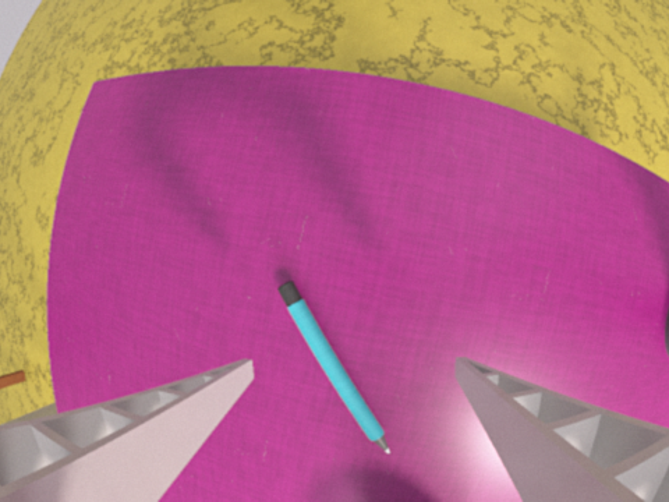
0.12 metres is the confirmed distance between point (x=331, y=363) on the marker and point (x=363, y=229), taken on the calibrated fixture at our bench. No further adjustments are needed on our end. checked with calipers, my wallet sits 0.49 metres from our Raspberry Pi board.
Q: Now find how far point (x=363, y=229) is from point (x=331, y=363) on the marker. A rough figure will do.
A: 0.12 metres, going by the figure you gave.
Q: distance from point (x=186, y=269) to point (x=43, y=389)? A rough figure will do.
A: Straight line: 2.95 metres.
